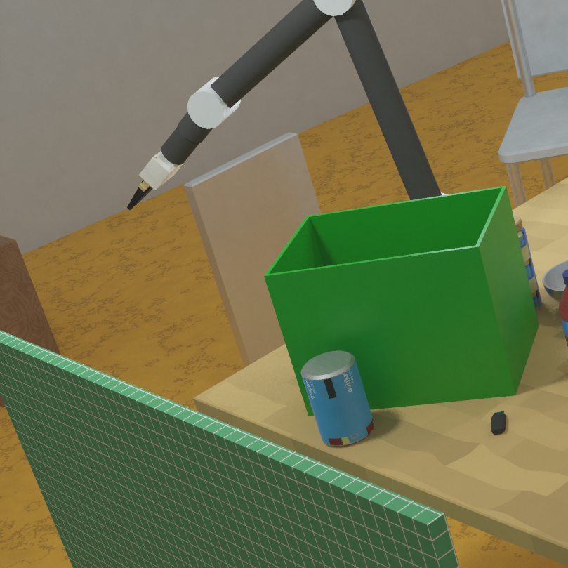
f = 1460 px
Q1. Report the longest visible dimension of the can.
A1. About 0.13 m

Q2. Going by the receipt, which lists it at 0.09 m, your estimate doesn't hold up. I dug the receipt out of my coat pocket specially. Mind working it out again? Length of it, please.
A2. 0.09 m

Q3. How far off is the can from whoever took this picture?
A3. About 1.37 m

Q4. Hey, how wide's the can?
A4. About 0.05 m

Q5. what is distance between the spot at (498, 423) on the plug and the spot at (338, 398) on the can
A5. About 0.15 m

